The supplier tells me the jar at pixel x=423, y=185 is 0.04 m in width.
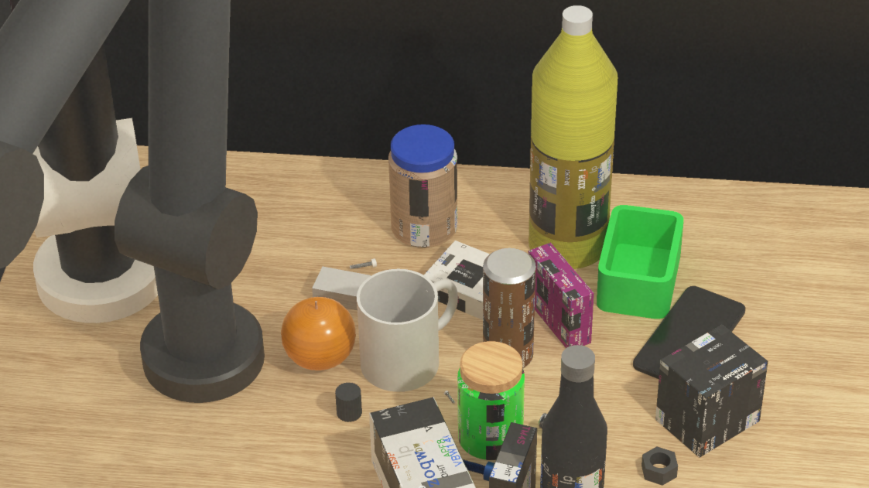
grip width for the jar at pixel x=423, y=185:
0.04 m
